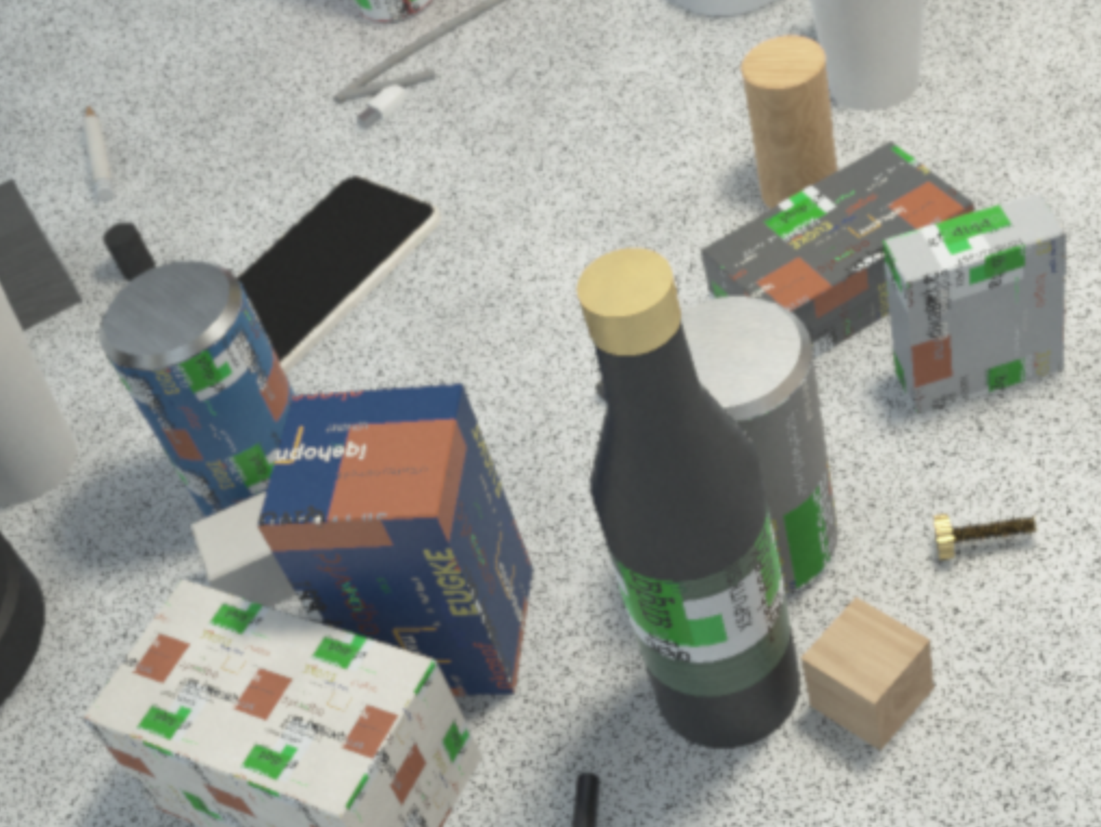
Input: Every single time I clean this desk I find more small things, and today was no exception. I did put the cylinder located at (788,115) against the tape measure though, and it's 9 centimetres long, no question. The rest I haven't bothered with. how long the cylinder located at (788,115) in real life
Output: 9 centimetres
